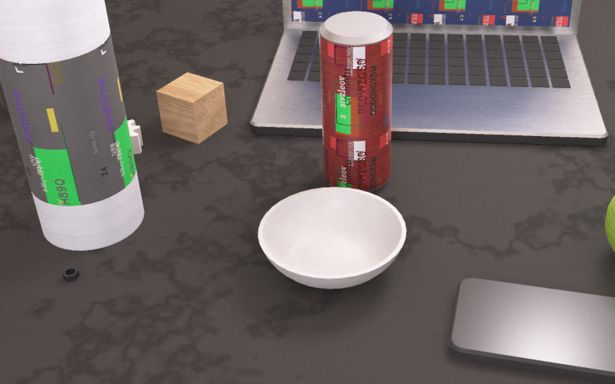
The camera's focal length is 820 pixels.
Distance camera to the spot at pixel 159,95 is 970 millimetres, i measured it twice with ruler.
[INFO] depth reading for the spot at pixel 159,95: 970 millimetres
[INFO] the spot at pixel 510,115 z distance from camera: 970 millimetres
